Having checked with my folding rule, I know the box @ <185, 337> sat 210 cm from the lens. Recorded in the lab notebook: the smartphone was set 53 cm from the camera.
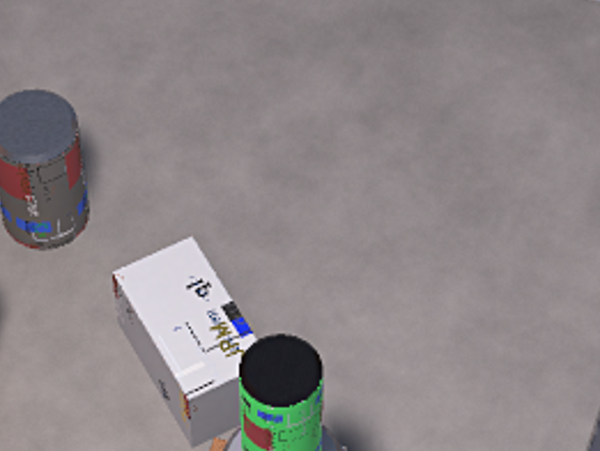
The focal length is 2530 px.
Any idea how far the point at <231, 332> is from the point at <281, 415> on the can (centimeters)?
25

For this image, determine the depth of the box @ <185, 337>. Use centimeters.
210

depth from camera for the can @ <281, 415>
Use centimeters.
186

